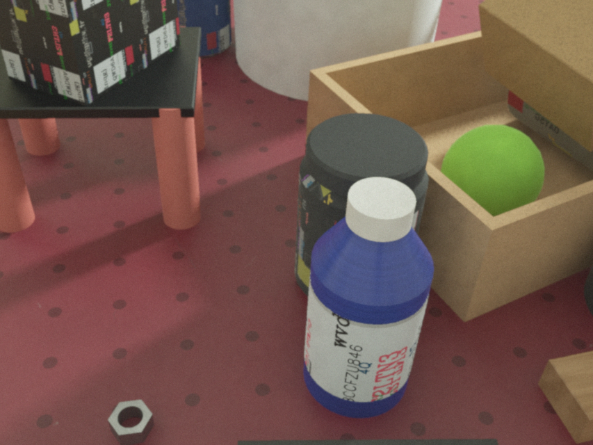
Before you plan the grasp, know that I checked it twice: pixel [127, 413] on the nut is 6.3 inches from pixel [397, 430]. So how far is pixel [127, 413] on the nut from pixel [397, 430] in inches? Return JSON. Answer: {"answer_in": 6.3}
